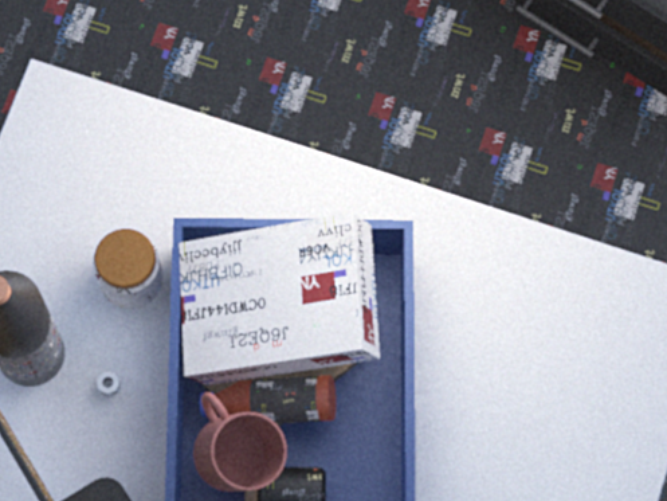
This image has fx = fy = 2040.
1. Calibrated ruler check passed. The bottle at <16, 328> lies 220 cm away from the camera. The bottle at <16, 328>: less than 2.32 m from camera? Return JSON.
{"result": true}
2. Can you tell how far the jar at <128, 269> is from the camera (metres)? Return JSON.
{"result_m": 2.36}
